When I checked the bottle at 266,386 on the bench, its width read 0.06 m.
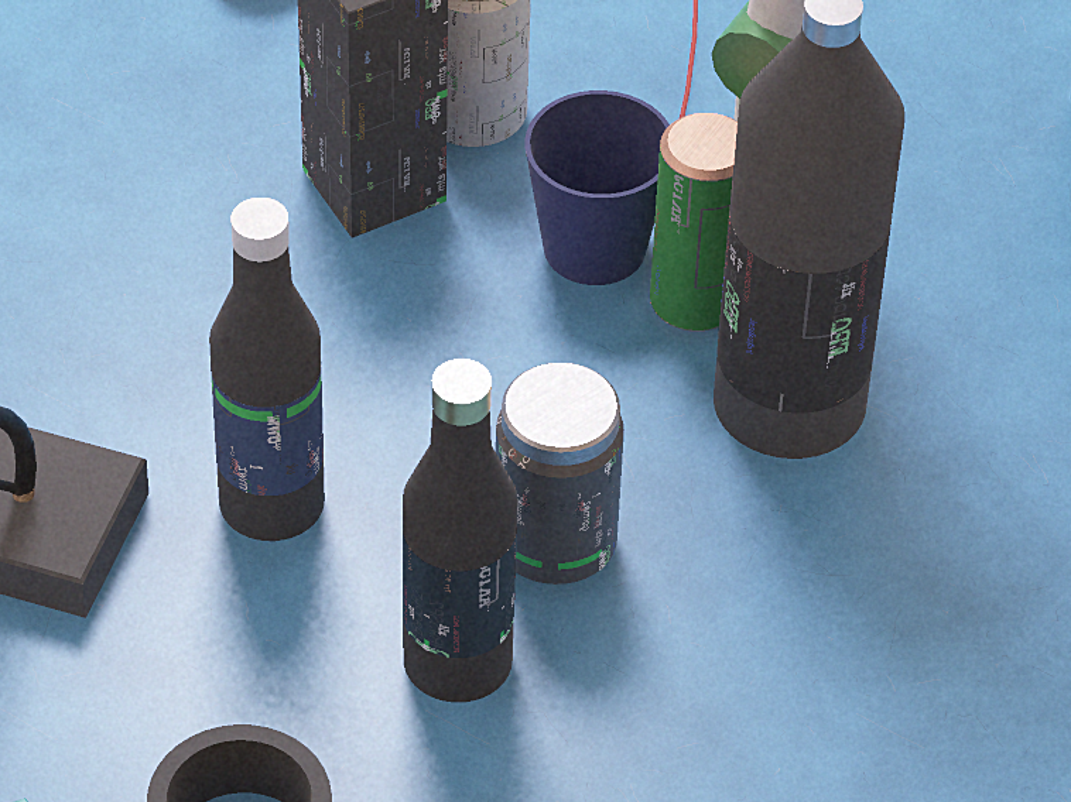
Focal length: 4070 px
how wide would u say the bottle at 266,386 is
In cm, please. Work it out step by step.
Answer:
Actual size = 6.0 cm (given)
Answer: 6.0 cm
